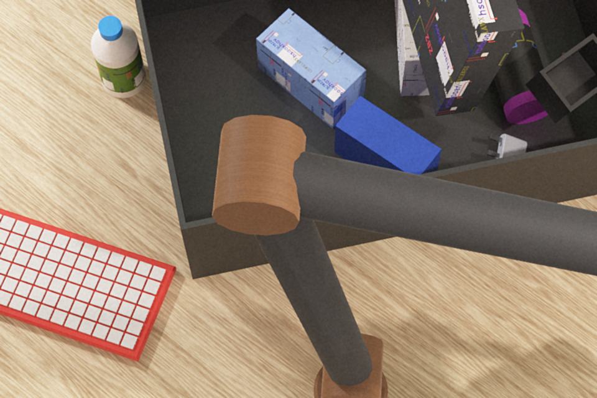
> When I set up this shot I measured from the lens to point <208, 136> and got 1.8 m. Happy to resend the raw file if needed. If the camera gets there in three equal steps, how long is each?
That comes to 0.6 m.
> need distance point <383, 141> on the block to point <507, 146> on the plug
Straight line: 0.17 m.
